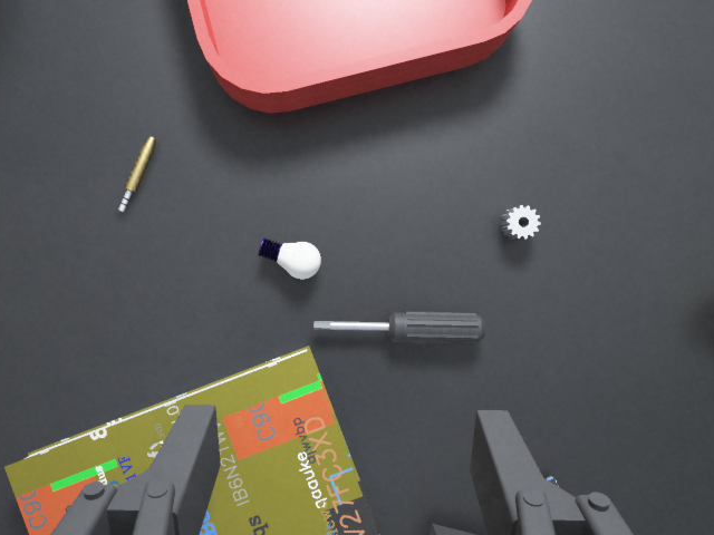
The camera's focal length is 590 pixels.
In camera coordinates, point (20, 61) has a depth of 35.1 centimetres.
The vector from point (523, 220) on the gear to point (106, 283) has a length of 25.5 centimetres.
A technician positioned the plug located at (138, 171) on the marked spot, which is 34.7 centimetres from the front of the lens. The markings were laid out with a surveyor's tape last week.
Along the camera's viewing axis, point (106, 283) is 35.1 centimetres out.
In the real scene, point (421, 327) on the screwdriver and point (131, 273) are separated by 17.8 centimetres, point to point.
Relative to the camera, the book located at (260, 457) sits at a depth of 32.8 centimetres.
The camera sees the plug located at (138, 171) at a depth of 34.7 centimetres.
